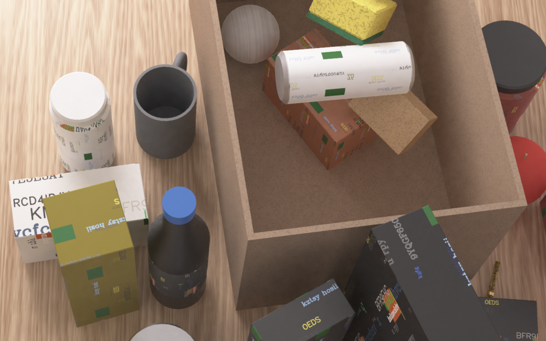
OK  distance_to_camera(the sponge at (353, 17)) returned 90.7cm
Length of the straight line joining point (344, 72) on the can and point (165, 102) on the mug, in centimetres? 19.3
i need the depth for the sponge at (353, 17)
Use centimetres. 90.7
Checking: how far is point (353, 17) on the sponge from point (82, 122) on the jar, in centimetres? 22.3
